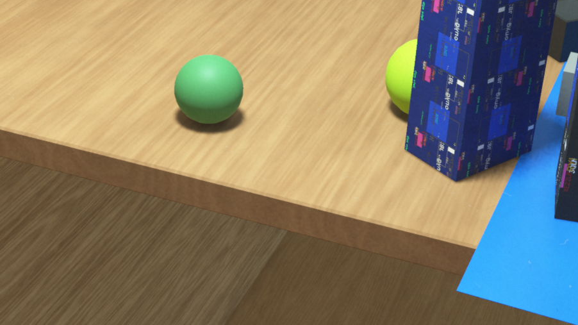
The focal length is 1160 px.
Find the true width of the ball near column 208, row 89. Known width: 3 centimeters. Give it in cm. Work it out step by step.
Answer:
Actual size = 3.0 cm (given)
There's nothing to calculate: the width is 3.0 cm.
